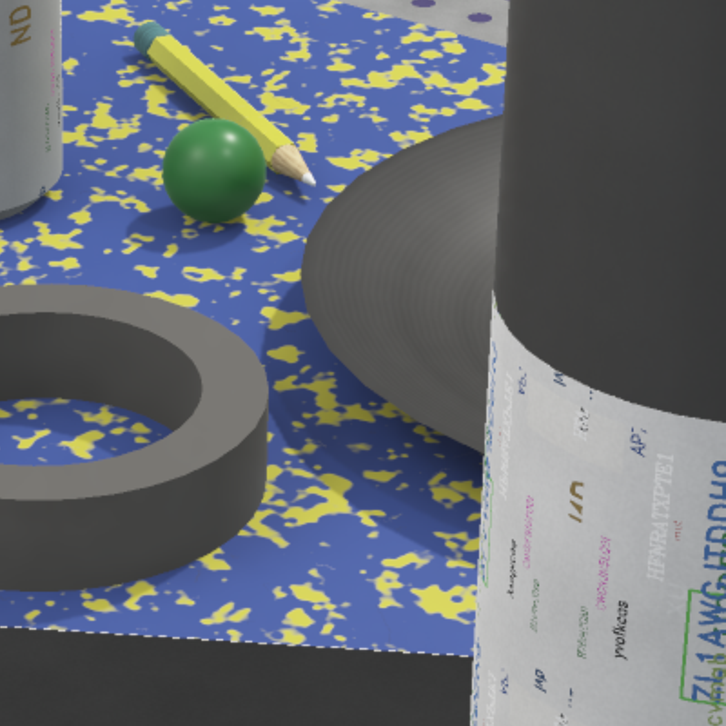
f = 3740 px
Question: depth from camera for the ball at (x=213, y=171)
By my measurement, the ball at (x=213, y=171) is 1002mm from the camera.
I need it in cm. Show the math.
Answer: Distance = 100.2 cm (from the question)
Answer: 100.2 cm
